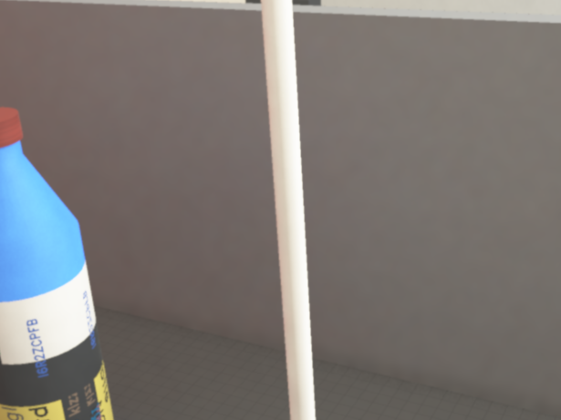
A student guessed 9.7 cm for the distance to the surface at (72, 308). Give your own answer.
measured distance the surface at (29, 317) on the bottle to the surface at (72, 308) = 2.4 cm
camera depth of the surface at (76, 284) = 46.6 cm
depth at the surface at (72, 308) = 46.5 cm
